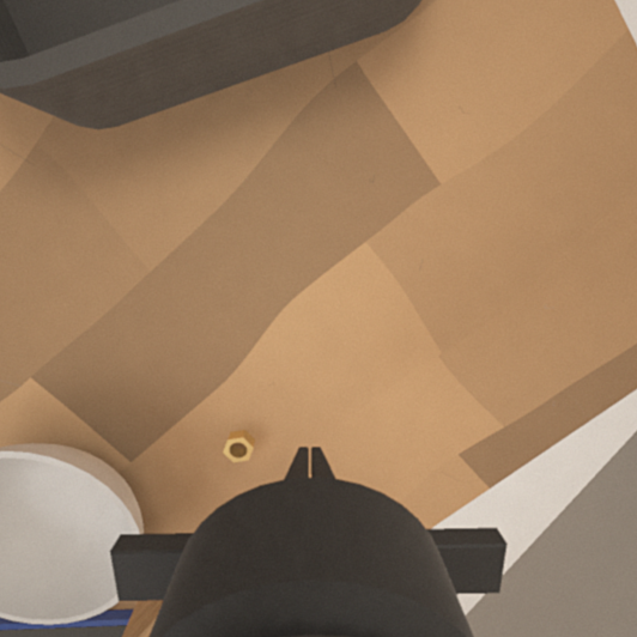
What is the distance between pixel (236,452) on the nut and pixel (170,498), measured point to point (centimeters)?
4.7 cm
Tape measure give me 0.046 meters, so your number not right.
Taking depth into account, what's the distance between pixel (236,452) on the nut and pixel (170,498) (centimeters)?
4.6 cm
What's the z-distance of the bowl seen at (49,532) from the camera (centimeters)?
17.4 cm
